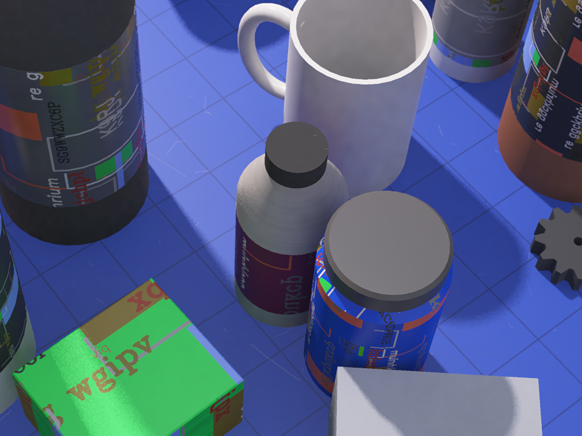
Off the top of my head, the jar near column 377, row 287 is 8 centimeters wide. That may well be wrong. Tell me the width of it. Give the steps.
Depth ≈ 59.4 cm
Opposite edges: (311, 287), (443, 305)
Apparent size = sqrt((443 - 311)^2 + (305 - 287)^2) = 133 px
Focal length ≈ 1250 px
Real size = depth * apparent size / focal length = 59.4 * 133 / 1250 = 6.3 cm
